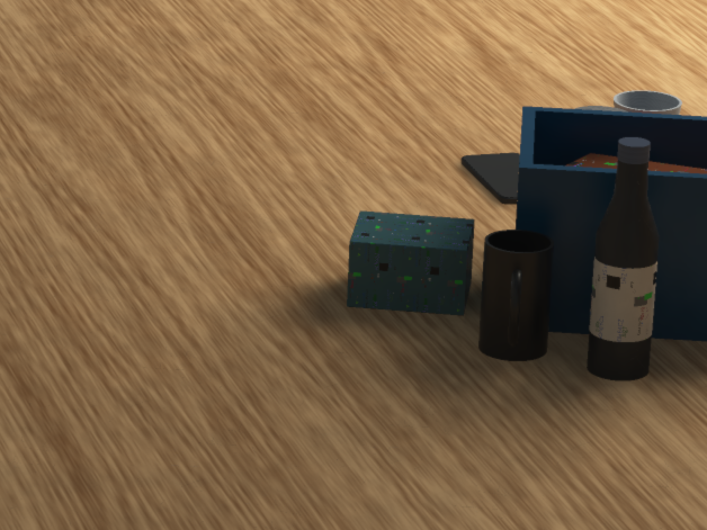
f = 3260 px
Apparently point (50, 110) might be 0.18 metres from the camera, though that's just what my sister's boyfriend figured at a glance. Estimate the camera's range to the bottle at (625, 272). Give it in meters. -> 3.09 metres
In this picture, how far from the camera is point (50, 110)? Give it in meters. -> 3.84 metres
